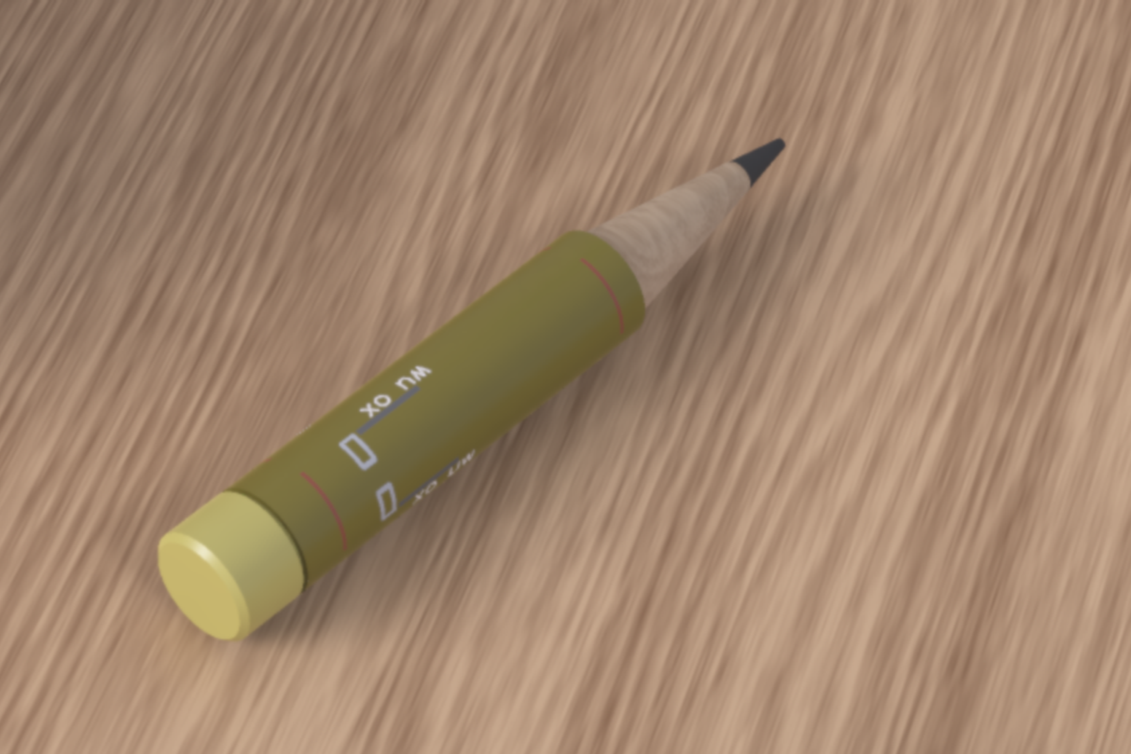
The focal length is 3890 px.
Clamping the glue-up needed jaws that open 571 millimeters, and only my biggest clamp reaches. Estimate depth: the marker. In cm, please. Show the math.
Actual span ~ 1.8 cm
Edges: (443, 324), (518, 423)
Apparent span = sqrt((518 - 443)**2 + (423 - 324)**2) = 124 px
Distance from the camera = focal length * actual span / apparent span = 3890 * 1.8 / 124 = 56.5 cm
